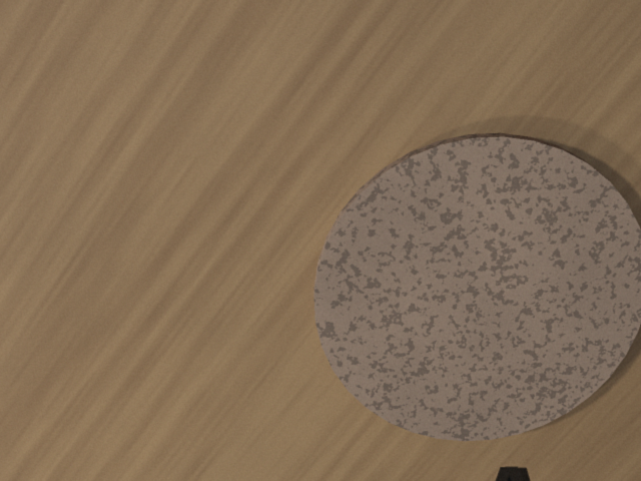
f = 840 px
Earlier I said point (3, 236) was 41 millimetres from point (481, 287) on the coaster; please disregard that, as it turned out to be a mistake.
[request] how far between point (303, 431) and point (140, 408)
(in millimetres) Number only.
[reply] 50
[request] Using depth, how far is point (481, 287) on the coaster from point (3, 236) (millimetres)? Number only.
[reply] 133
